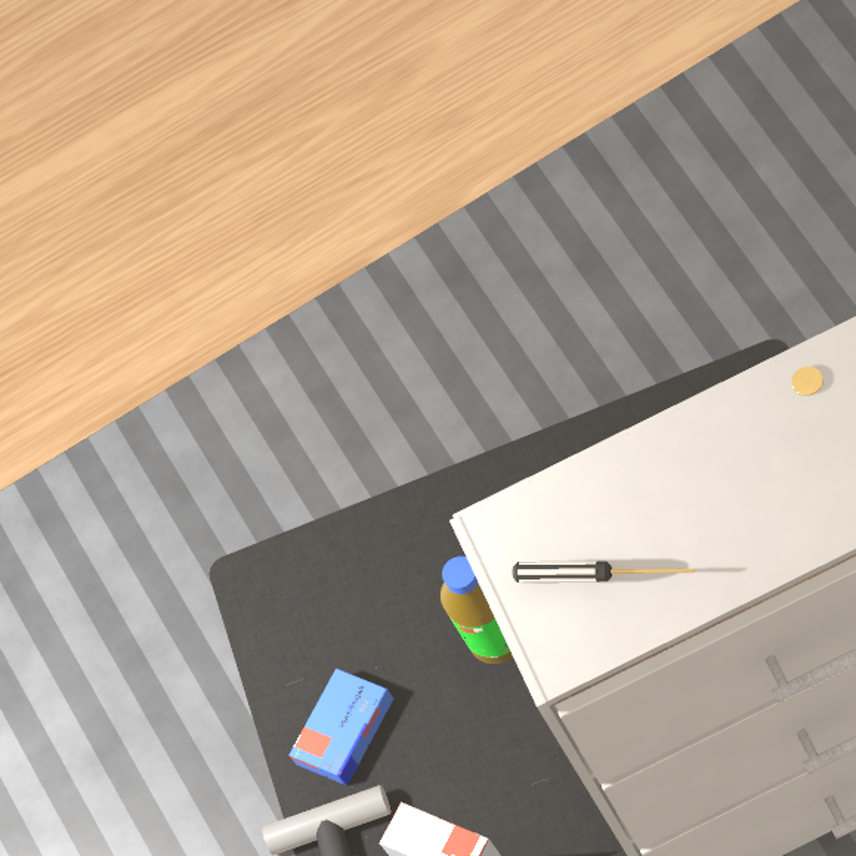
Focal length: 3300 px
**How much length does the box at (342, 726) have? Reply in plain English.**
Somewhere around 0.3 feet.

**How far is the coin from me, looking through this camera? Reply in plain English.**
It's about 8.2 feet away.

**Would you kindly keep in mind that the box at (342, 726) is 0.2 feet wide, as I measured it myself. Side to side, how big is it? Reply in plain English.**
0.2 feet wide.

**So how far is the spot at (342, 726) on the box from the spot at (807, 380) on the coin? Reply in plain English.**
Straight line: 2.2 feet.

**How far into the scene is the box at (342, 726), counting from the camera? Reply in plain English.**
The depth is 9.7 feet.

